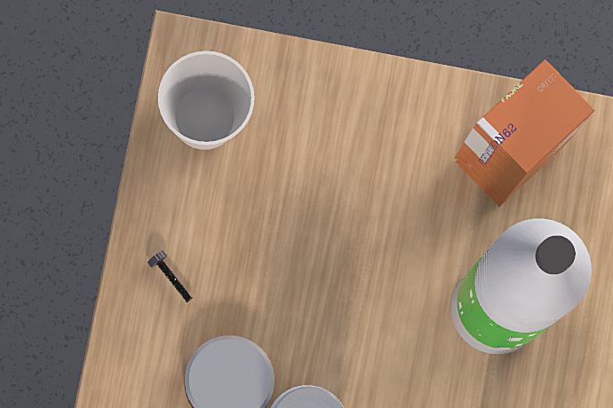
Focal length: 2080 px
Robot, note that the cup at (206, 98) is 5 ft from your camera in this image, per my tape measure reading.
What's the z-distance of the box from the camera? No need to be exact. Approx. 5 ft.
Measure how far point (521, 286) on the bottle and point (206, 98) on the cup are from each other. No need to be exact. Approx. 1 ft.
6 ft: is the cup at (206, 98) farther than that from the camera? No.
